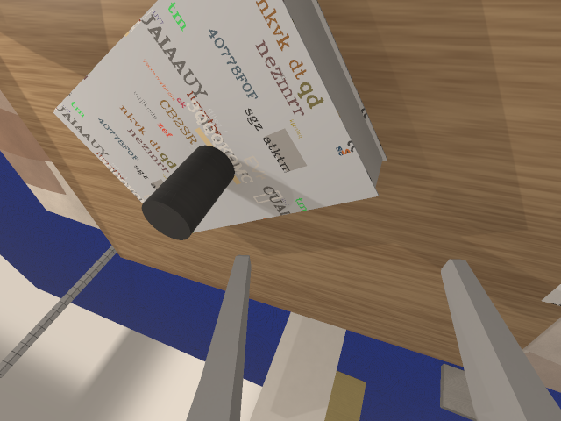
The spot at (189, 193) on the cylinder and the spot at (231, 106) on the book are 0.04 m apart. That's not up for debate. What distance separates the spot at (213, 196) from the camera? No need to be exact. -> 0.14 m.
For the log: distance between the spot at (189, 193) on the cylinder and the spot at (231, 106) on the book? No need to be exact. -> 0.04 m.
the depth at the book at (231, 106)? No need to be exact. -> 0.13 m.
